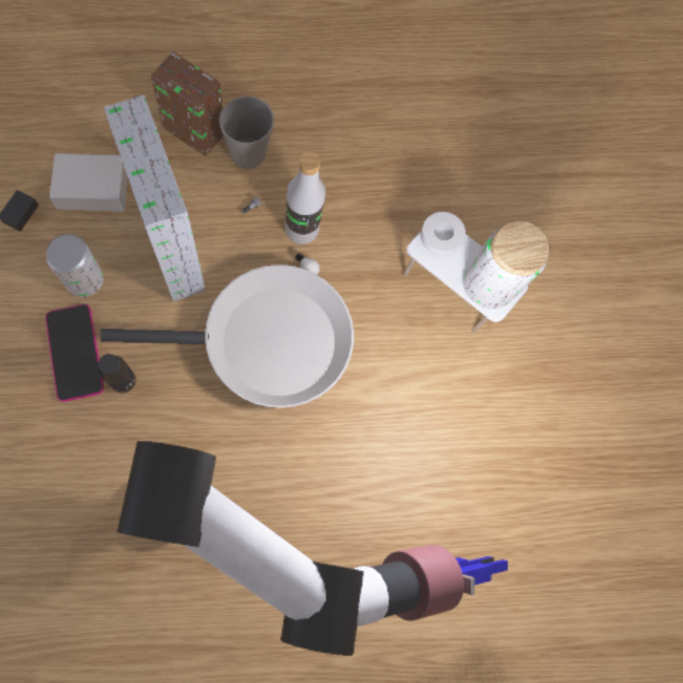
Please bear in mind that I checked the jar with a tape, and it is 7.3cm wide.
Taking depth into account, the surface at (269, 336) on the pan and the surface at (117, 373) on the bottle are 23.1cm apart.
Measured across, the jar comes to 7.3cm.
